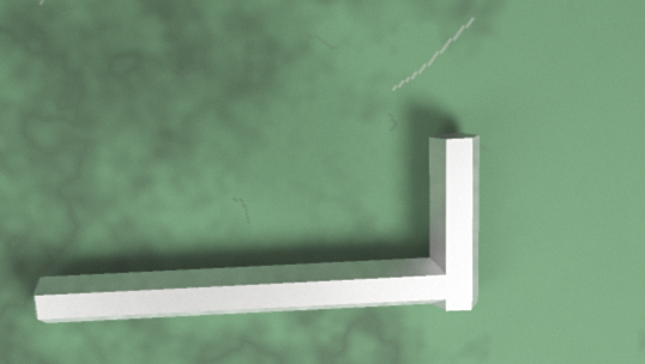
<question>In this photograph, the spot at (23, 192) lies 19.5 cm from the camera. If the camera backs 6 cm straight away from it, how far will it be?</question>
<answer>25.5 cm</answer>
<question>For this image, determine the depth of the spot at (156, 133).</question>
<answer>19.4 cm</answer>
